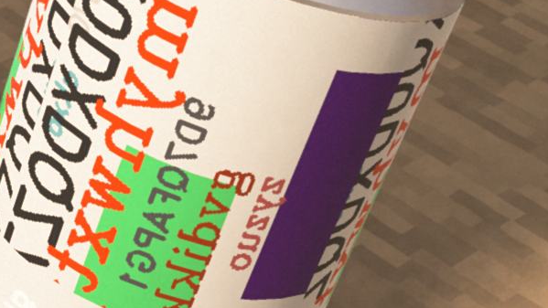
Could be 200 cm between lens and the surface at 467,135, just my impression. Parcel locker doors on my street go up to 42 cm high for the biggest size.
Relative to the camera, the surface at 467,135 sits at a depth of 193 cm.
